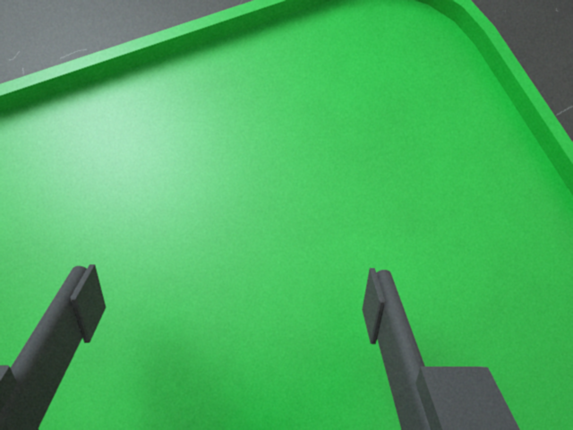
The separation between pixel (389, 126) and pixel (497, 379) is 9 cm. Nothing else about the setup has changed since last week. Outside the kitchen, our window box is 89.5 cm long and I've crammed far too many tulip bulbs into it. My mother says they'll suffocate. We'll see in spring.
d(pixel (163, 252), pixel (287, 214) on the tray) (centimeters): 4.3
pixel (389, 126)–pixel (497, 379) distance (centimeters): 9
